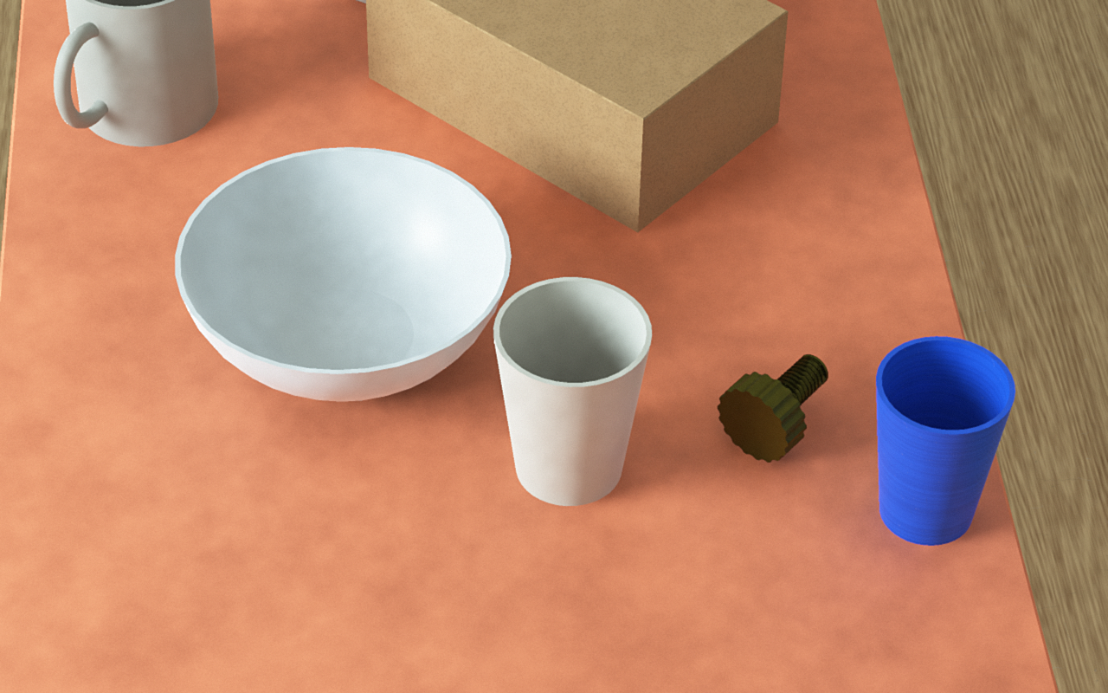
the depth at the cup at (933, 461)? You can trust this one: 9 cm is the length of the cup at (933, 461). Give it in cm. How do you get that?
Real size = 9.0 cm (given)
Endpoints: (945, 337), (945, 543)
Apparent size = 543 − 337 = 206 px
Focal length ≈ 2890 px
Depth = focal length × real size / apparent size = 2890 × 9.0 / 206 = 126.3 cm
